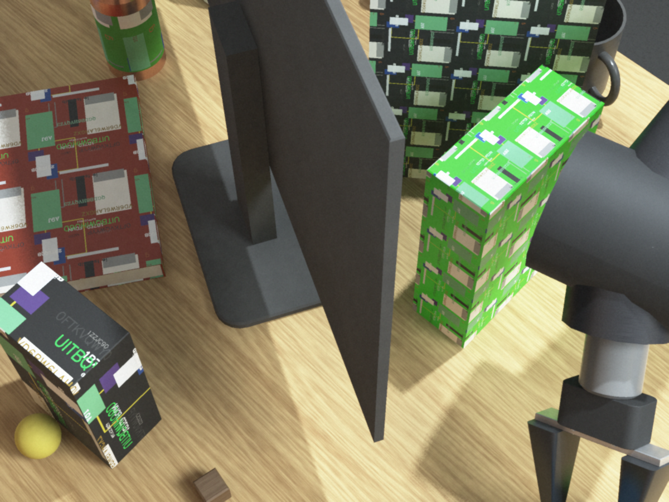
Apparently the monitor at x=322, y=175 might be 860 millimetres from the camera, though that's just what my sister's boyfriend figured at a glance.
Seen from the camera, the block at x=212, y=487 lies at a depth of 902 millimetres.
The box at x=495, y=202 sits 813 millimetres from the camera.
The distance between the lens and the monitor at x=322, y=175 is 708 millimetres.
